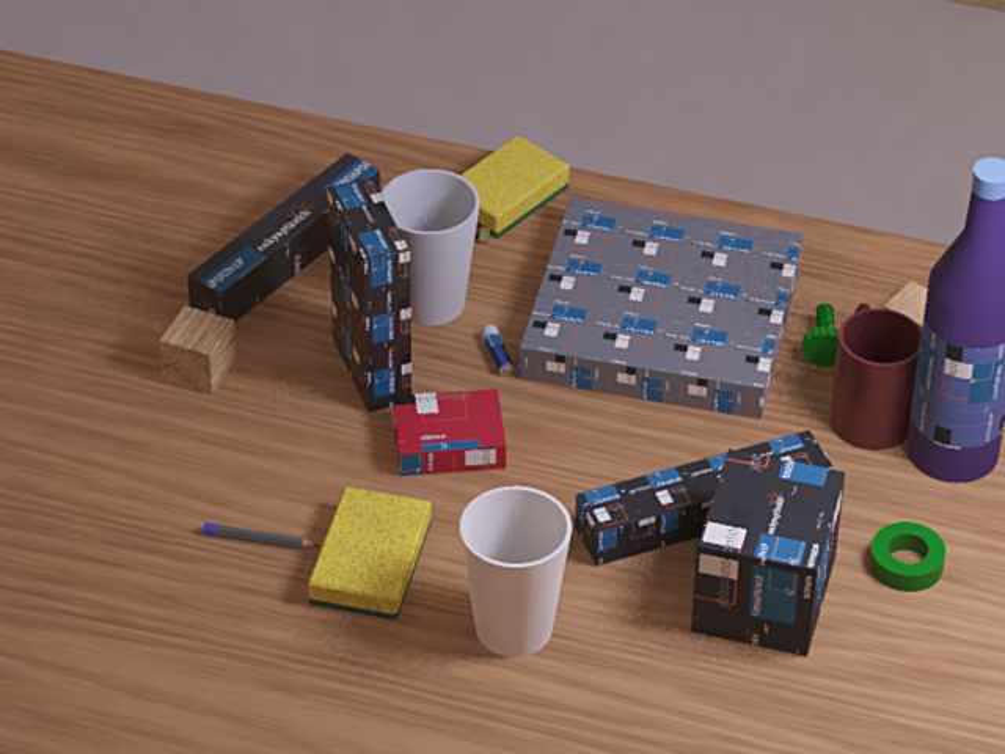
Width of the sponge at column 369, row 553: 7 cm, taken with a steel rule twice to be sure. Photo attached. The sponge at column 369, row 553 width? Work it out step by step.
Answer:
Physical size = 7.0 cm, as given
So the width is 7.0 cm.
